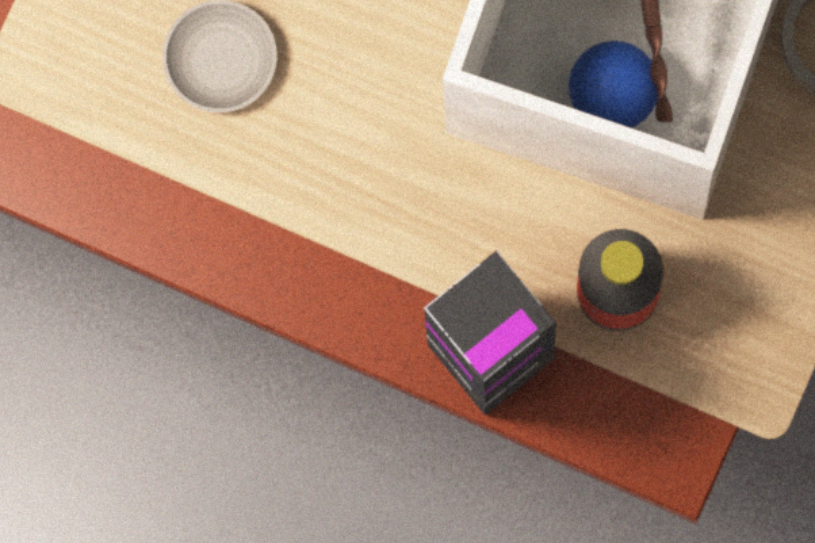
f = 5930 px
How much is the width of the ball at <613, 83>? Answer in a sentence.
I'd put it at 7 cm.
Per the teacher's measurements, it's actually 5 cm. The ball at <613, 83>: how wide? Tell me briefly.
5 cm
